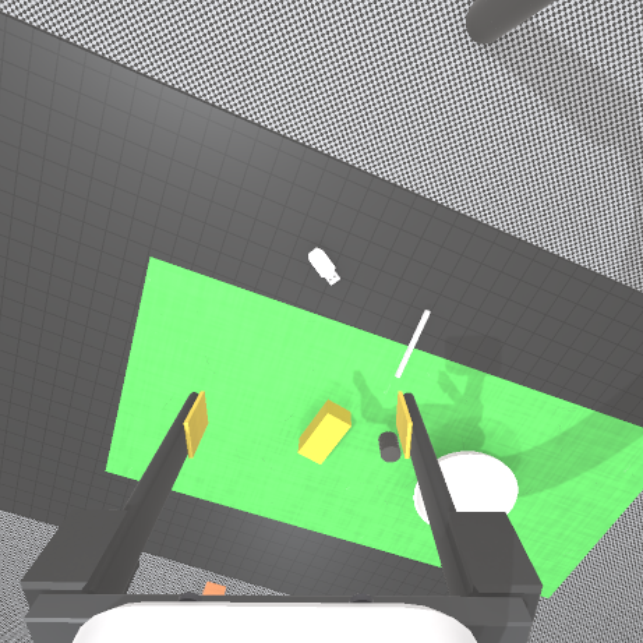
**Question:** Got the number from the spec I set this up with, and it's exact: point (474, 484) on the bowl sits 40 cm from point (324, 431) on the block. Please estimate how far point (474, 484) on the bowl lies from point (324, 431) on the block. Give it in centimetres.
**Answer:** 40

